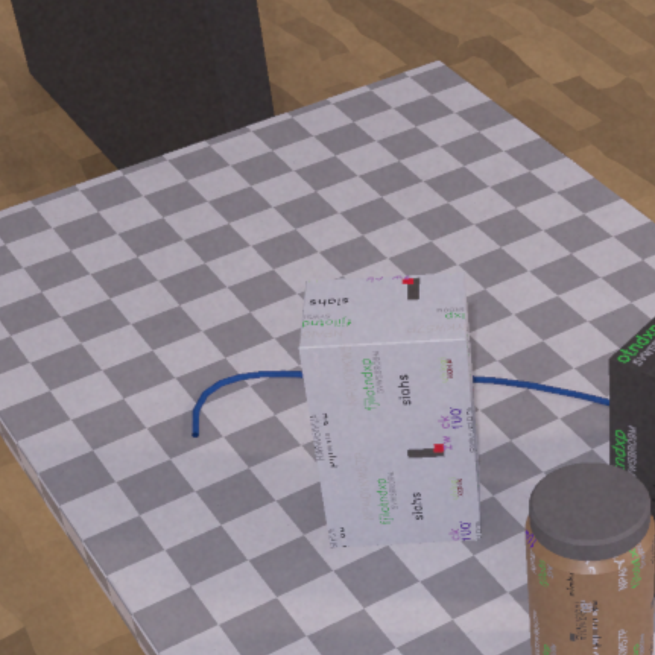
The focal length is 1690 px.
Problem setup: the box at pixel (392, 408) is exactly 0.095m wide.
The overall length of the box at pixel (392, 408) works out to 0.171m.
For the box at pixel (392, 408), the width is 0.095m.
